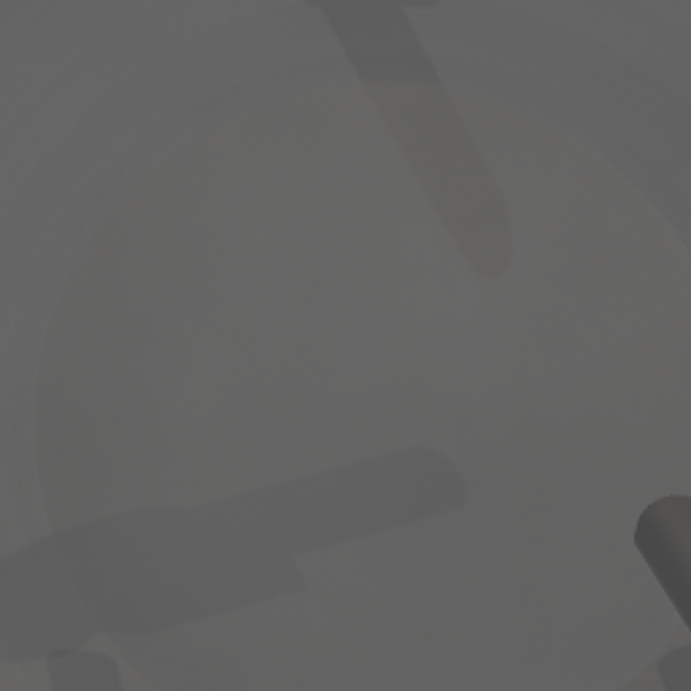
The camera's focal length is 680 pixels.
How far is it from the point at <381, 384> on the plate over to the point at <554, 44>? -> 2.5 inches
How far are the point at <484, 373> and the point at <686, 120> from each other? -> 2.1 inches
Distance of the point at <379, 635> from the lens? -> 5 inches
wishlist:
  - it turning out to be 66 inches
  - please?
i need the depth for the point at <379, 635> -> 5 inches
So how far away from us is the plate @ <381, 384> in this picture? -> 4.8 inches
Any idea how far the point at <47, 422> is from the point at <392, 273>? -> 2.7 inches
